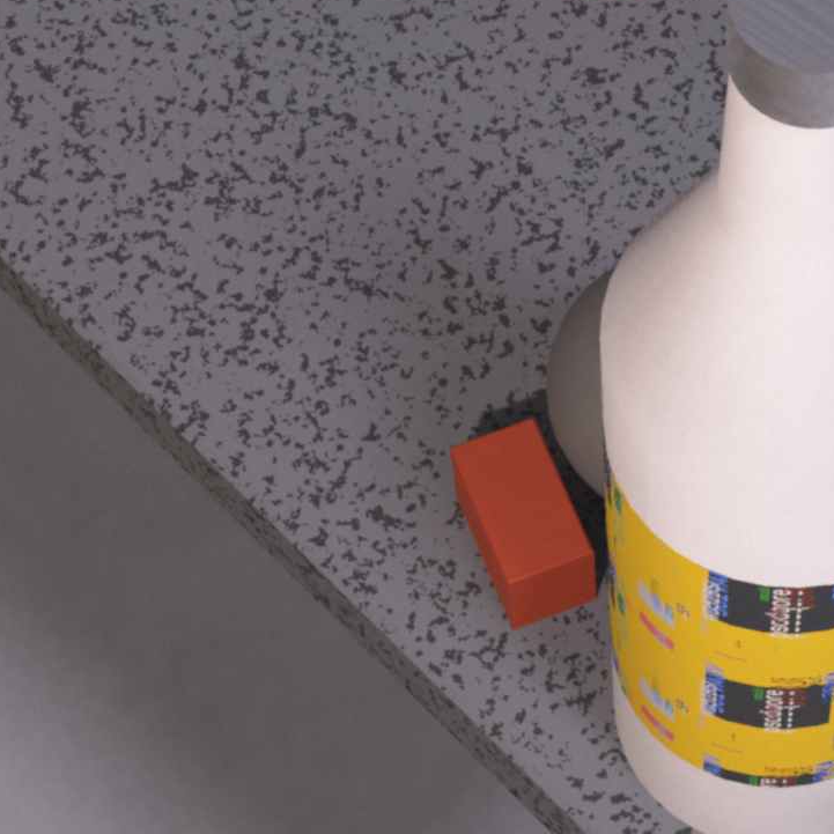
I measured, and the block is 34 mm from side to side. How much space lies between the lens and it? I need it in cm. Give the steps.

Physical size = 3.4 cm (your figure)
Edge pixels: (476, 543), (570, 503)
Size in pixels = √((570 - 476)² + (543 - 503)²) = 102 px
Focal length ≈ 3380 px
Distance = focal length × physical size / size in pixels = 3380 × 3.4 / 102 = 112.7 cm
